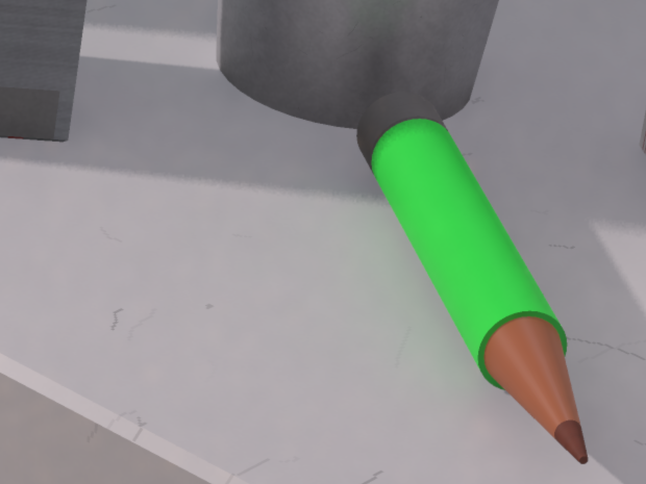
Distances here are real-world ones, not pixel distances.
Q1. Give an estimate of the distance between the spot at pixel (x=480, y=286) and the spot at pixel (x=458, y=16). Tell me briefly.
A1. Somewhere around 8.6 cm.

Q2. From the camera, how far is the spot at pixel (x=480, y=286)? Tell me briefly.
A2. Around 81.8 cm.

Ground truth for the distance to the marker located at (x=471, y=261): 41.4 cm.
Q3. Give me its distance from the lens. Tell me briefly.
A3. It's 41.4 cm.

